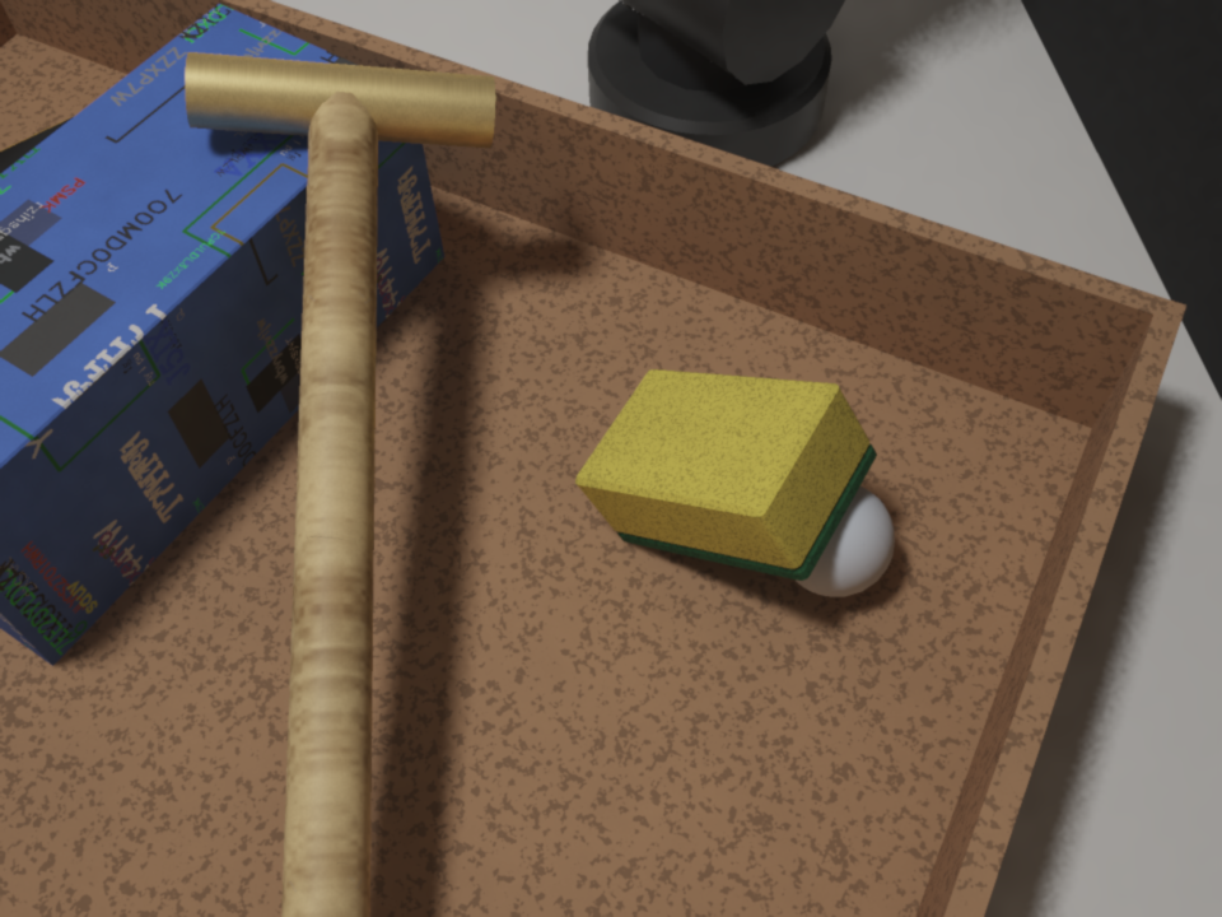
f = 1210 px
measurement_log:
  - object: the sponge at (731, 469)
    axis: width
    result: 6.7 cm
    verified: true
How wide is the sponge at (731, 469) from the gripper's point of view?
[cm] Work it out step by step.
Actual size ≈ 6.7 cm (as stated)
Answer: 6.7 cm
